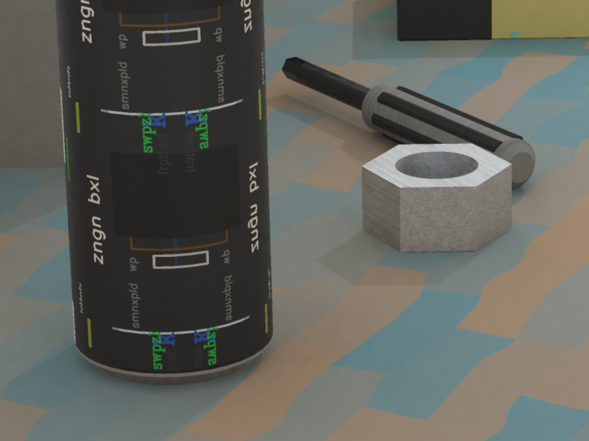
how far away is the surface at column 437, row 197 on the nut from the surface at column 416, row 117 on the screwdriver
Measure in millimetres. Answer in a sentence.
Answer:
Taking depth into account, the surface at column 416, row 117 on the screwdriver and the surface at column 437, row 197 on the nut are 85 mm apart.
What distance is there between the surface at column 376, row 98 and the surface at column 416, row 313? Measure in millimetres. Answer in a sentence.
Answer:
Measured in 3D, the distance from the surface at column 376, row 98 to the surface at column 416, row 313 is 152 mm.
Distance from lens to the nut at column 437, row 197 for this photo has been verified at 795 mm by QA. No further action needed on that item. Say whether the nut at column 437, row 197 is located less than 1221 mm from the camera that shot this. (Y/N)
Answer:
Y
